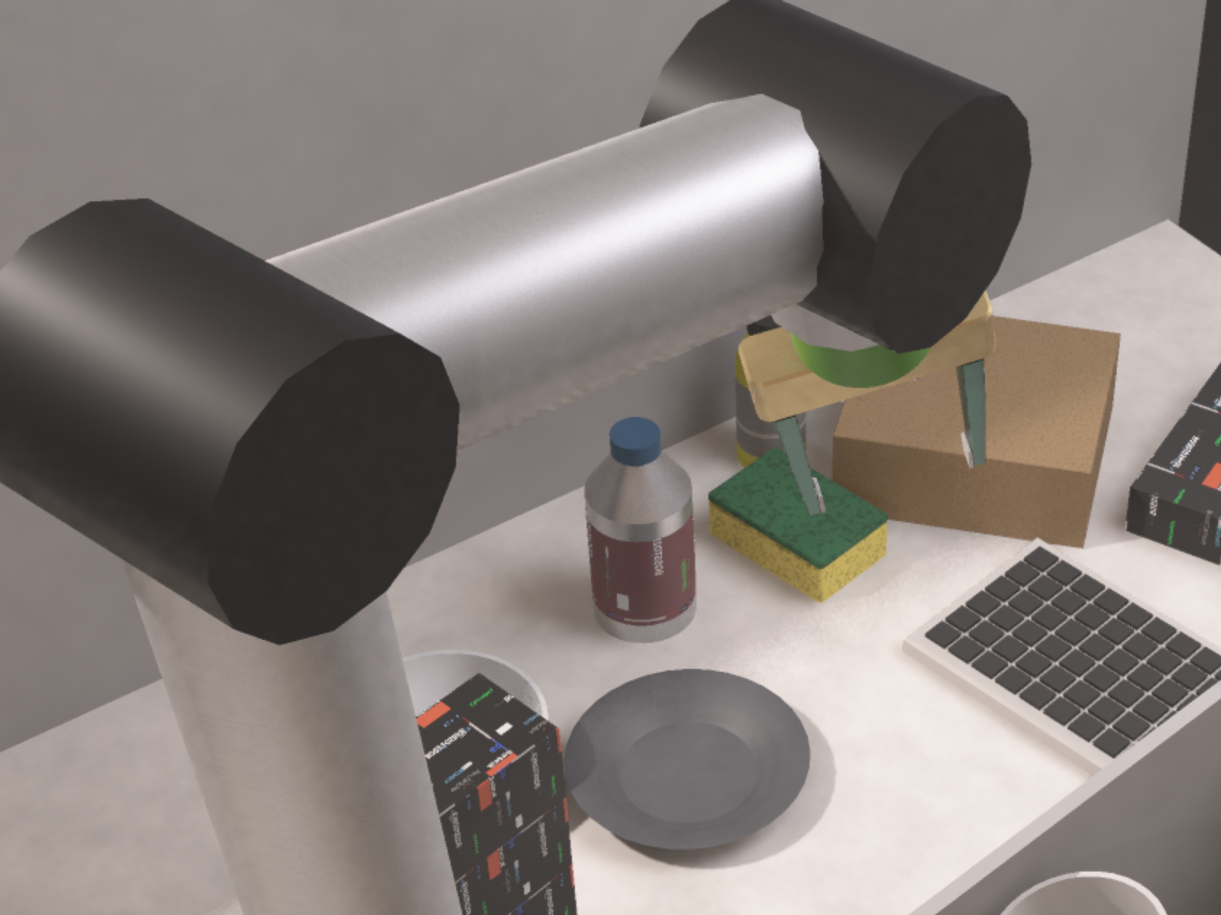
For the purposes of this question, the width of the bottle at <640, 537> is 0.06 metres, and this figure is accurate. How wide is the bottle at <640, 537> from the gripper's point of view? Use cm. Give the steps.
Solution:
Real size = 6.0 cm (given)
So the width is 6.0 cm.
